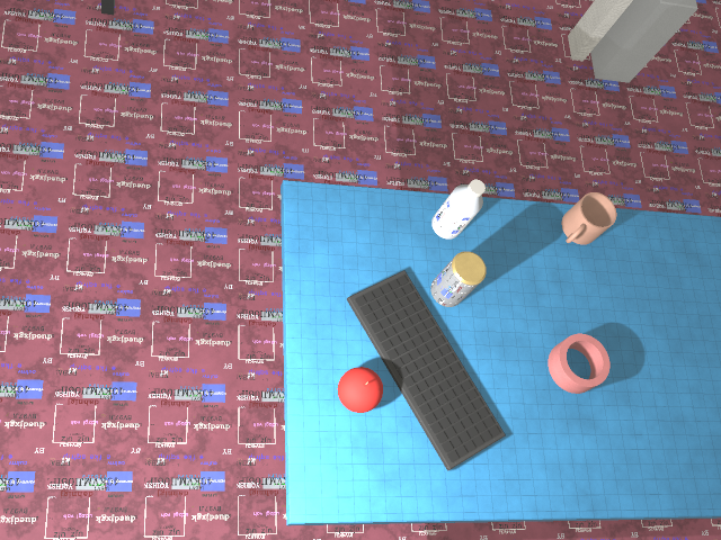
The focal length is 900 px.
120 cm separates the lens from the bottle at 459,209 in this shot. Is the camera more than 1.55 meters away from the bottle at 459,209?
No.
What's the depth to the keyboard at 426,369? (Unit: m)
About 1.17 meters.
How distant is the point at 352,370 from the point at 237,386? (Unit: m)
About 0.65 meters.
